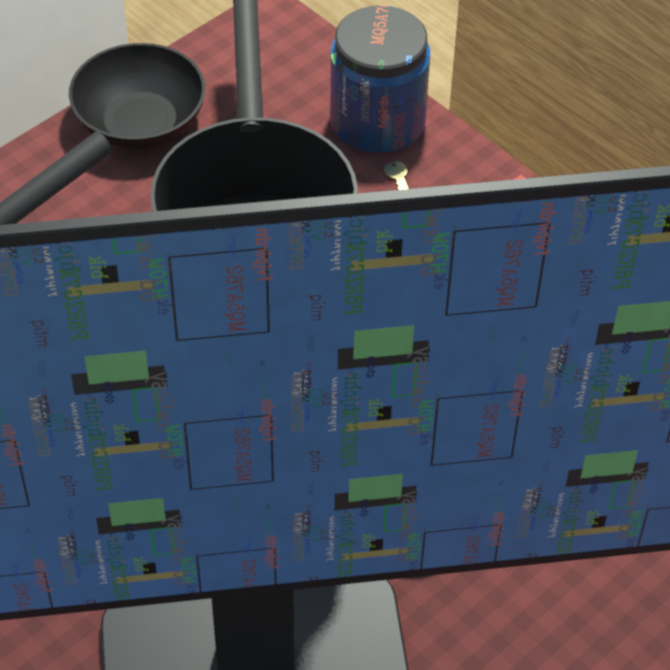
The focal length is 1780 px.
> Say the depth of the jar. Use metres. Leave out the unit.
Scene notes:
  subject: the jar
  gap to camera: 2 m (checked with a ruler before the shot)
2
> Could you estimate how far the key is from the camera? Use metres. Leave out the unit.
2.1
